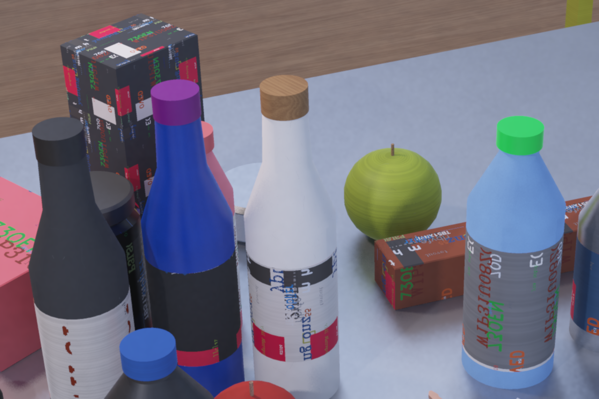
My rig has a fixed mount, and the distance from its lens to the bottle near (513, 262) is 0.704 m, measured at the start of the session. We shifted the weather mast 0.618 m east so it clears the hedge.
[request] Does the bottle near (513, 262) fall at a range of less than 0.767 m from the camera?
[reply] yes
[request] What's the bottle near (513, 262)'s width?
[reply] approx. 0.053 m
